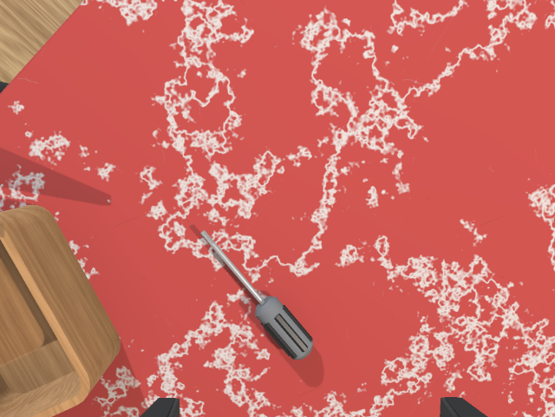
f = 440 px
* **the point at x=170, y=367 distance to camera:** 299 mm
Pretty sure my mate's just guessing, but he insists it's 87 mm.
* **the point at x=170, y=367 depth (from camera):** 299 mm
